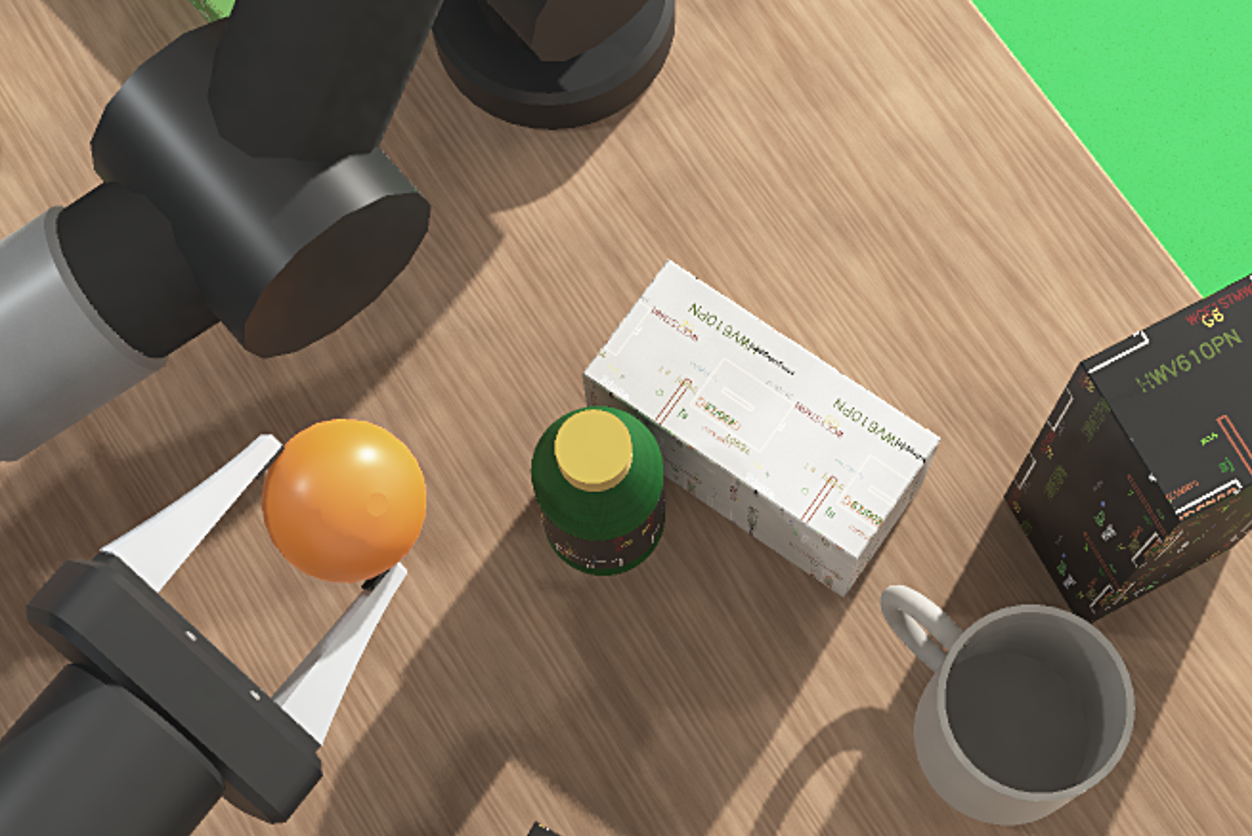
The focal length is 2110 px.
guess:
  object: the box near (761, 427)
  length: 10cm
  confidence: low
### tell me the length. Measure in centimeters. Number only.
14

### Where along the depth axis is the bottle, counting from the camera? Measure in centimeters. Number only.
83.5

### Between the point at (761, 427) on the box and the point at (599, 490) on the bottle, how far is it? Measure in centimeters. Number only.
7.8

